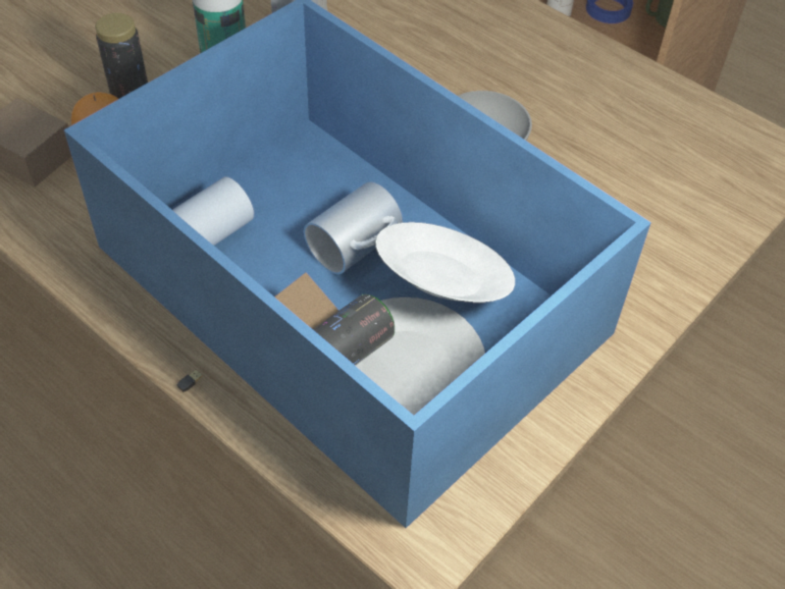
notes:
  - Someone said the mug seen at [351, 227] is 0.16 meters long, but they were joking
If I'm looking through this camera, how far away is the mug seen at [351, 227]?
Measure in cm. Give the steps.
Actual span ≈ 13.6 cm
Edge pixels: (314, 256), (393, 199)
Span in pixels = √((393 − 314)² + (256 − 199)²) = 97 px
Focal length ≈ 1030 px
Distance = focal length × actual span / span in pixels = 1030 × 13.6 / 97 = 144.4 cm
